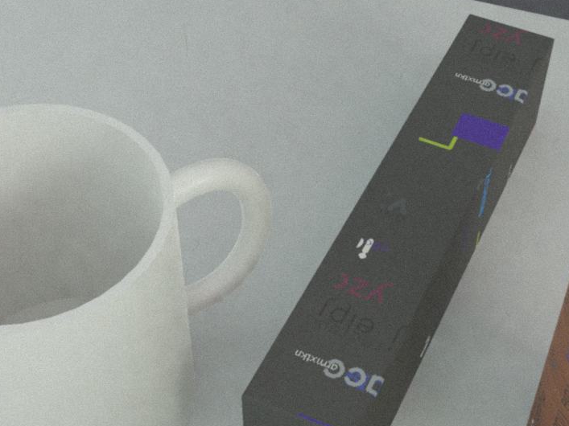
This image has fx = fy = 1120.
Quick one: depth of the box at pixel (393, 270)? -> 0.364m
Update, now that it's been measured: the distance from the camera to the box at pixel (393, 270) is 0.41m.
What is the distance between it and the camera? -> 0.41m
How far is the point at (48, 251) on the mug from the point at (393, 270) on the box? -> 0.136m
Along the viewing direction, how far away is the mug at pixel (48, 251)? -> 0.442m
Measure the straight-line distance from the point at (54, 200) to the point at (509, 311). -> 0.19m
